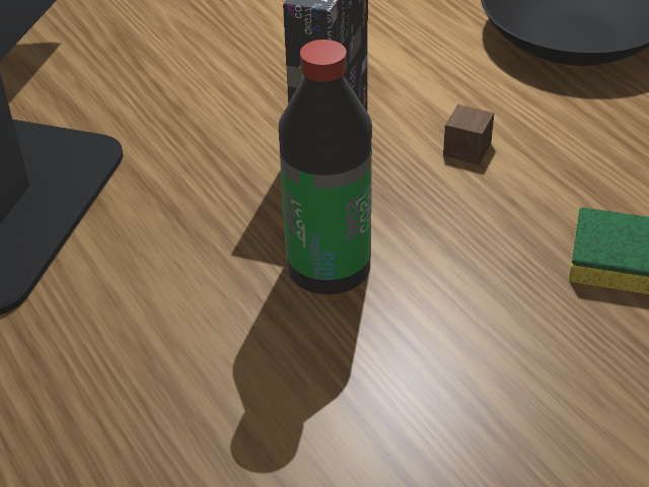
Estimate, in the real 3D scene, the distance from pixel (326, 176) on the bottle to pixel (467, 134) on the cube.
213 mm
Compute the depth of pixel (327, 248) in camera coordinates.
783 mm
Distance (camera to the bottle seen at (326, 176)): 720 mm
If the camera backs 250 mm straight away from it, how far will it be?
970 mm
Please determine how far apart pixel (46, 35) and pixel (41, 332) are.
403 mm
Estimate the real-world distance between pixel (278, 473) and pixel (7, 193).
329 mm
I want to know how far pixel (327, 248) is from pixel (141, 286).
145 mm
